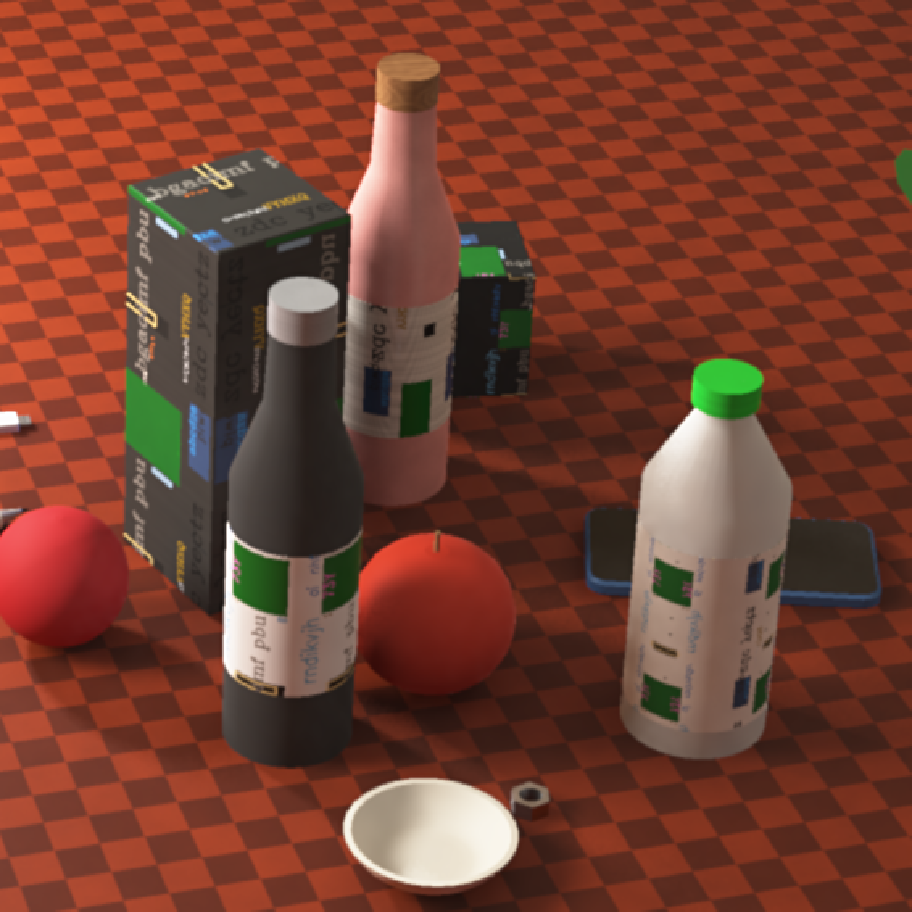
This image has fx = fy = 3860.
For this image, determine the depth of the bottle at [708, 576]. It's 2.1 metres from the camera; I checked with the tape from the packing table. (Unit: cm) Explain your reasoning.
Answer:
Depth = 210.0 cm (as stated)
No estimate is needed, so the answer is 210.0 cm.
